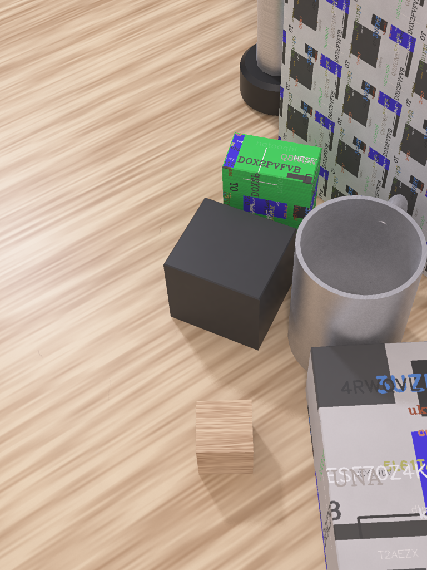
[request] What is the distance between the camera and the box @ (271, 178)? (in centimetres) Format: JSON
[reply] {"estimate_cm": 54.9}
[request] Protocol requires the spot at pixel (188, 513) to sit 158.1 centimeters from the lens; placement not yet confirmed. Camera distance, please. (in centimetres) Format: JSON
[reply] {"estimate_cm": 50.7}
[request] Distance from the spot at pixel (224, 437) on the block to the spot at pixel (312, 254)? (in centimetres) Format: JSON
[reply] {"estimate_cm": 13.6}
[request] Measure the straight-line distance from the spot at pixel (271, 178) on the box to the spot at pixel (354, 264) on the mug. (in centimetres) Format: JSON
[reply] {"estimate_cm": 8.4}
